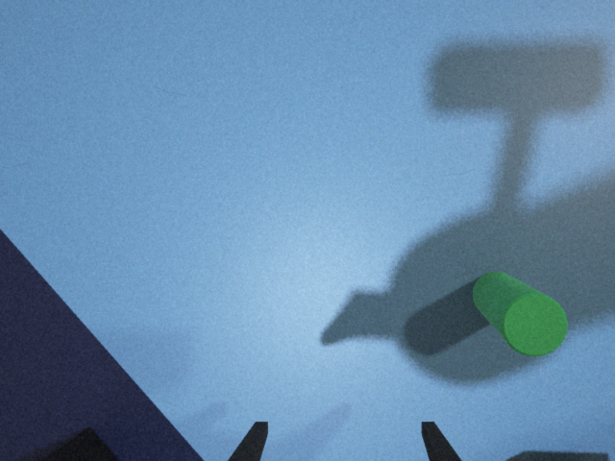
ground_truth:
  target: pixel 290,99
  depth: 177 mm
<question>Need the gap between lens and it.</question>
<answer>177 mm</answer>
